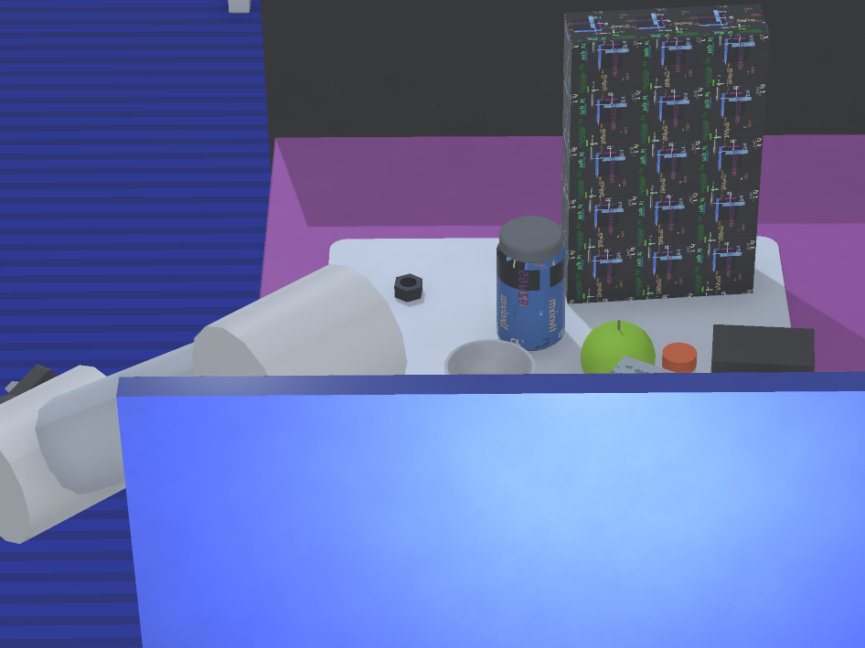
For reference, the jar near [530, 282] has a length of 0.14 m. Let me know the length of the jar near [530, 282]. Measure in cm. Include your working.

Physical size = 14.0 cm, as given
So the length is 14.0 cm.
